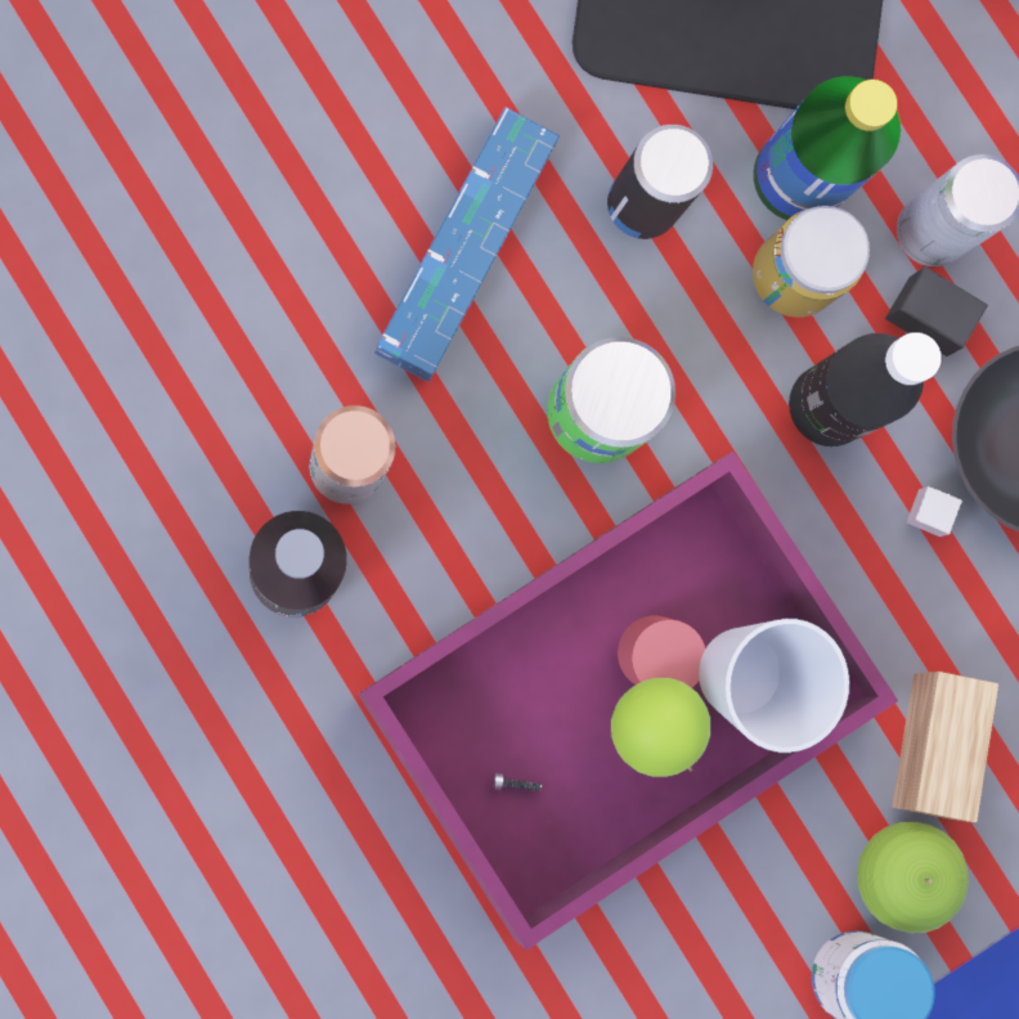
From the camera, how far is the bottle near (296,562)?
5 ft
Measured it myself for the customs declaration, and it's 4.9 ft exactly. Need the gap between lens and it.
4.9 ft
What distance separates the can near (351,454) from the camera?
5.1 ft
